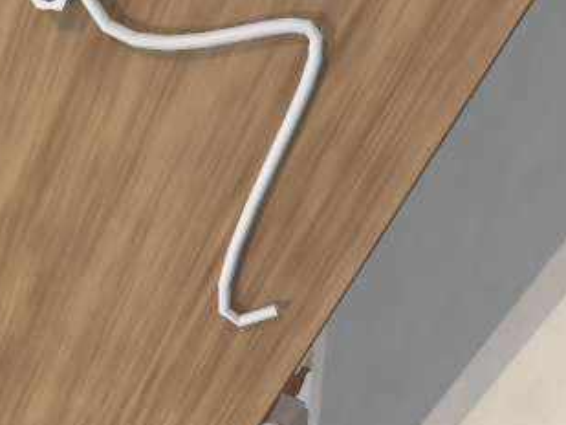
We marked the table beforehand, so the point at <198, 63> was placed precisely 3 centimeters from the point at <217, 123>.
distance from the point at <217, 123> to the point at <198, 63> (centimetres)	3
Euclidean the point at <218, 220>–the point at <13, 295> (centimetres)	12.5
